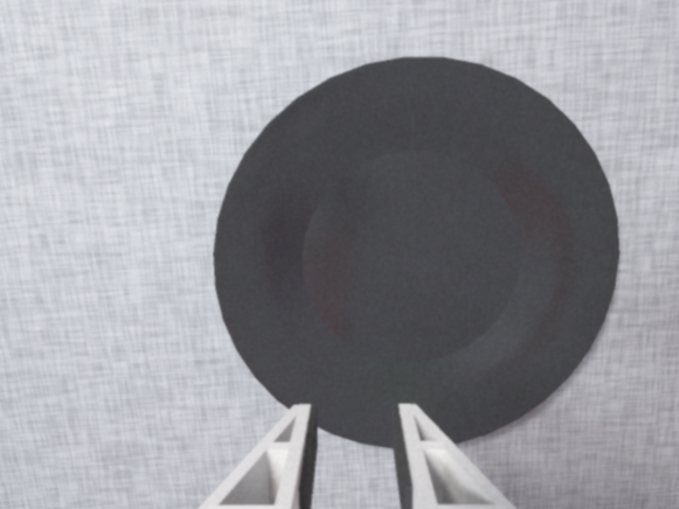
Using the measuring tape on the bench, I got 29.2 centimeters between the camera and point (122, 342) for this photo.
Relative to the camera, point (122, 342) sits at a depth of 29.2 centimeters.
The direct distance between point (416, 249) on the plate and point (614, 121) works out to 11.5 centimeters.
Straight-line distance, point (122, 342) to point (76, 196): 8.1 centimeters.
